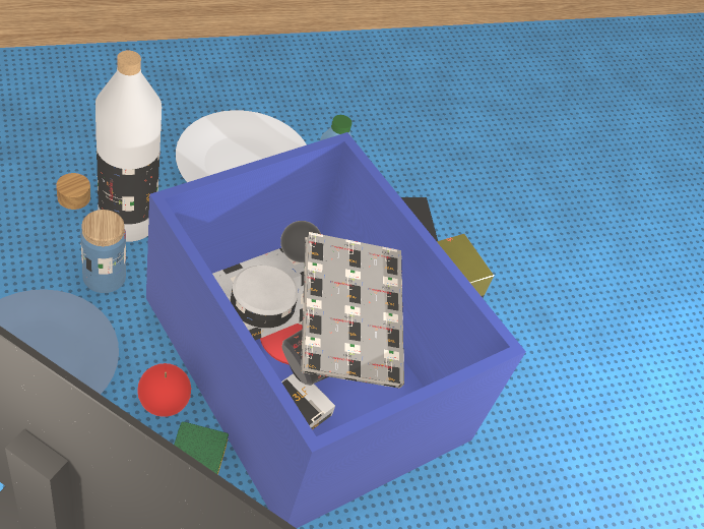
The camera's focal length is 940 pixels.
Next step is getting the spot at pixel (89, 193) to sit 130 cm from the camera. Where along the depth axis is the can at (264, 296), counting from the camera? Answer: 118.3 cm
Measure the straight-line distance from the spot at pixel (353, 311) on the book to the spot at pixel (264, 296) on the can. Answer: 11.8 cm
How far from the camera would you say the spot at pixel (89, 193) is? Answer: 141.7 cm
